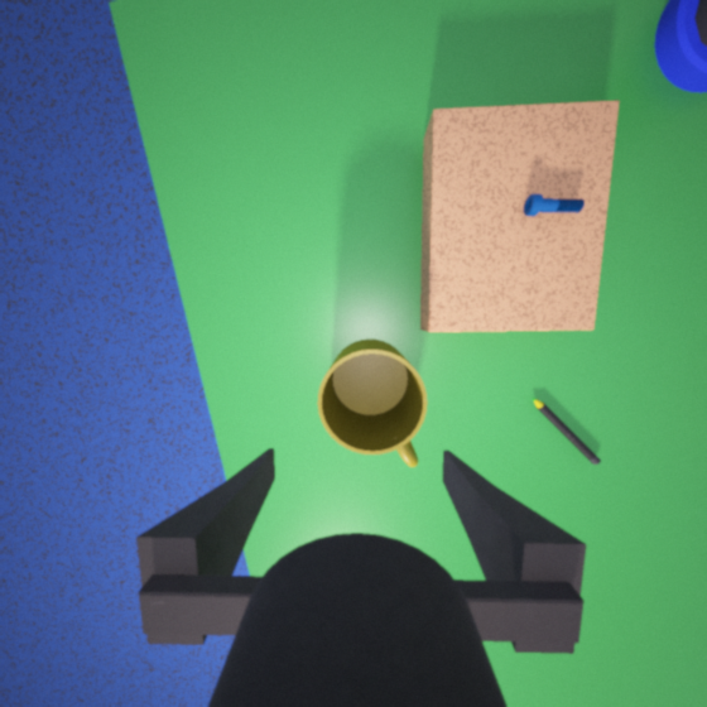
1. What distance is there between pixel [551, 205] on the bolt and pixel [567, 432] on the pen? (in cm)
21.8 cm
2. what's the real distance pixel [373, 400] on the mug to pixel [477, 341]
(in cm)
12.3 cm
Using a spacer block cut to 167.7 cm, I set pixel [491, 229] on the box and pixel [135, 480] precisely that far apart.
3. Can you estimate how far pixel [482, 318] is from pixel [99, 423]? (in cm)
163.7 cm
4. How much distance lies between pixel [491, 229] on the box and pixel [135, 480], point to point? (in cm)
167.7 cm
